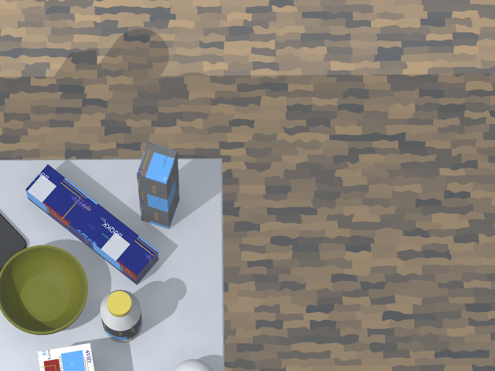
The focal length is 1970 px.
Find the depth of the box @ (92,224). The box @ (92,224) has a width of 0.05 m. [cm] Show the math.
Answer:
Physical span = 5.0 cm, as given
Endpoints: (79, 239), (104, 208)
Span in the image = √((104 − 79)² + (239 − 208)²) = 40 px
Distance from the camera = focal length × physical span ÷ span in the image = 1970 × 5.0 ÷ 40 = 246.2 cm
